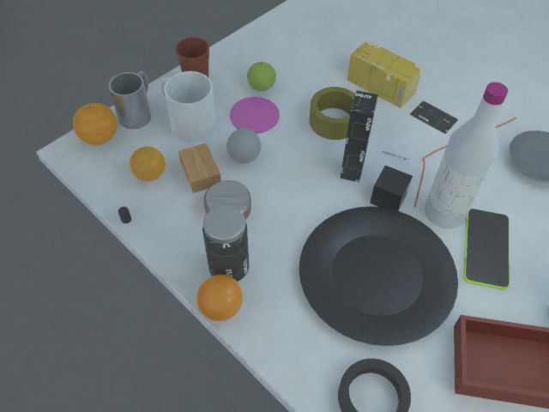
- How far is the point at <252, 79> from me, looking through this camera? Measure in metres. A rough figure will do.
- 1.21 m.
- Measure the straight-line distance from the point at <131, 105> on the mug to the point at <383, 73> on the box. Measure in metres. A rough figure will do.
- 0.51 m.
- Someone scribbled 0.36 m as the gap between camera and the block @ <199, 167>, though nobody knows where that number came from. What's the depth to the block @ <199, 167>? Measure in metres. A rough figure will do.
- 1.08 m.
